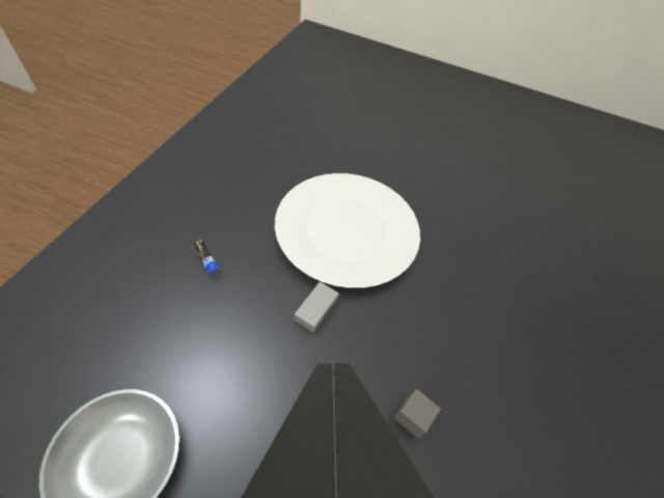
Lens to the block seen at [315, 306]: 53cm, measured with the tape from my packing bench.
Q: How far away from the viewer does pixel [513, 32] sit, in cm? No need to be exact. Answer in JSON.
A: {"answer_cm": 91}
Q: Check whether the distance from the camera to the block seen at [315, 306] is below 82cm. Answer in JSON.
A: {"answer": true}
